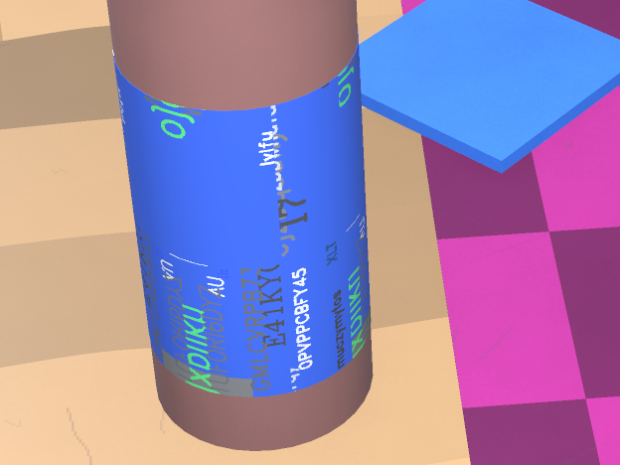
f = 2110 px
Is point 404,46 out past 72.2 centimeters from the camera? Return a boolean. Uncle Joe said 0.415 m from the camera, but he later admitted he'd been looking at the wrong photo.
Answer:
False
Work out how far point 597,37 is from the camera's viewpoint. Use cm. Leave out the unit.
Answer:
53.5
